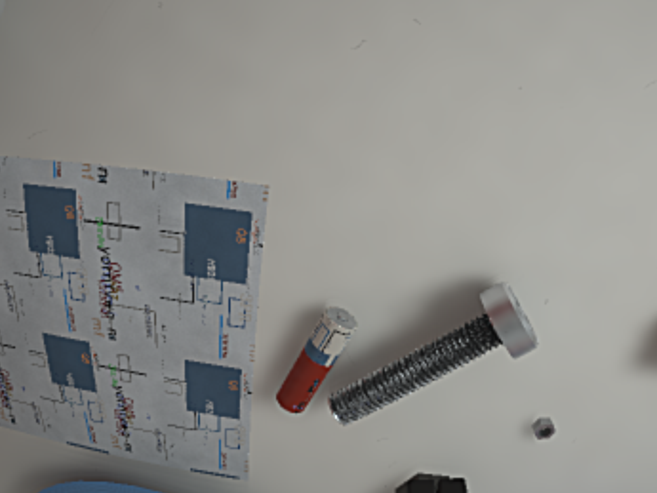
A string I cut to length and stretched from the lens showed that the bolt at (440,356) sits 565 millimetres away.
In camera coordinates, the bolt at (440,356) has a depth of 565 millimetres.
